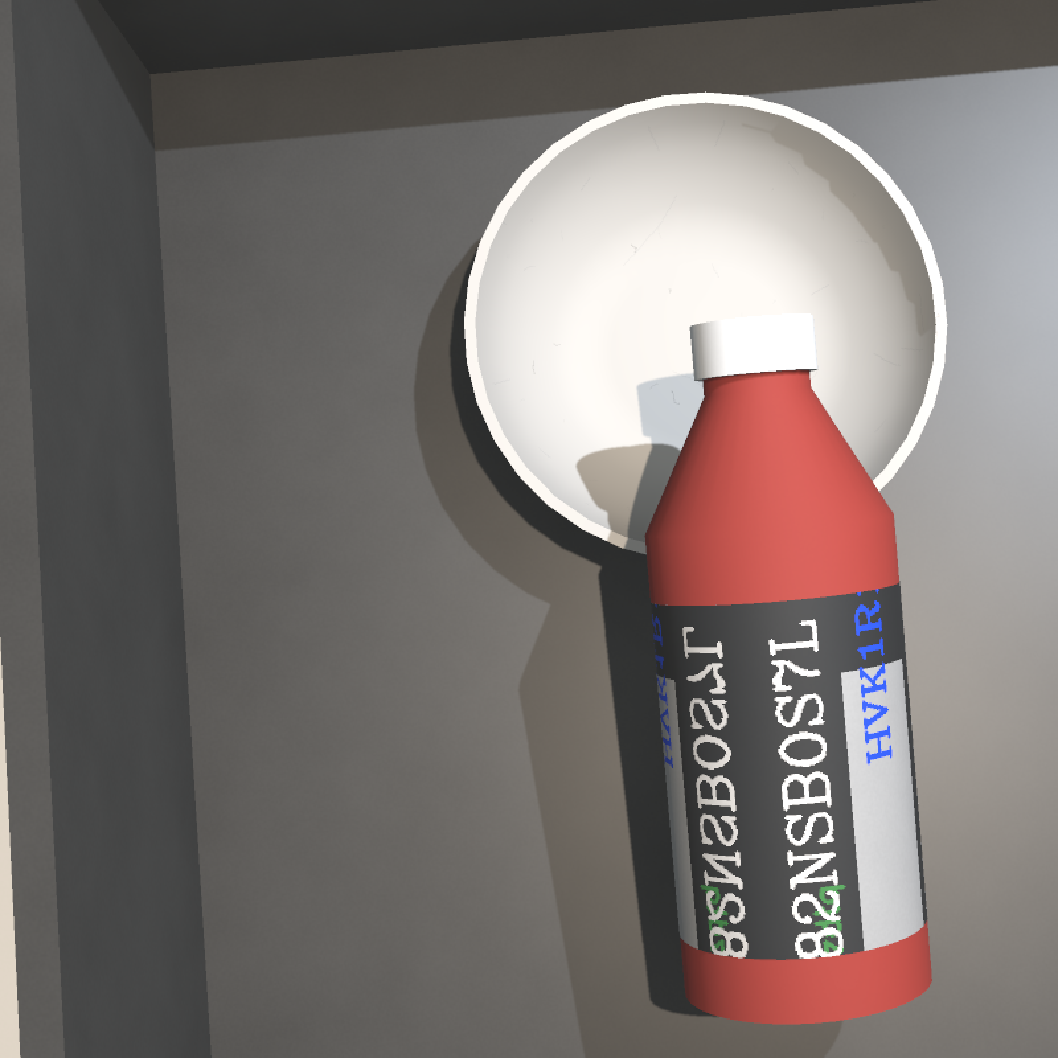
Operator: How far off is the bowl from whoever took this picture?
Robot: 0.491 m
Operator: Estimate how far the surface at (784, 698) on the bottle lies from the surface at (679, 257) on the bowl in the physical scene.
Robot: 0.156 m
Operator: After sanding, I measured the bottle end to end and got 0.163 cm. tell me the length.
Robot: That 0.163 cm doesn't fit this picture. I'd estimate 0.163 m.
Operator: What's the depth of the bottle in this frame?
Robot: 0.389 m
